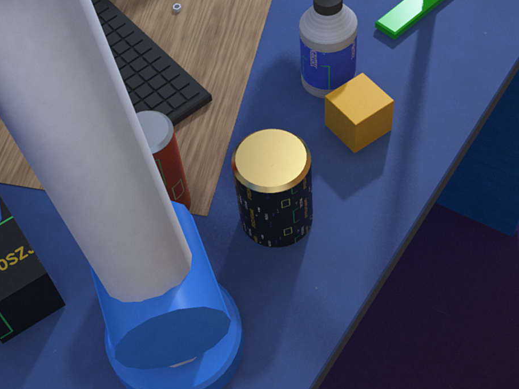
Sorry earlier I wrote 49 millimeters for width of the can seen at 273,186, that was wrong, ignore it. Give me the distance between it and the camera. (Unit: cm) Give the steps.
Actual span ~ 7.0 cm
Endpoints: (235, 189), (311, 186)
Span in the image = sqrt((311 - 235)**2 + (189 - 186)**2) = 76 px
Focal length ~ 860 px
Distance from the camera = focal length * actual span / span in the image = 860 * 7.0 / 76 = 79.2 cm
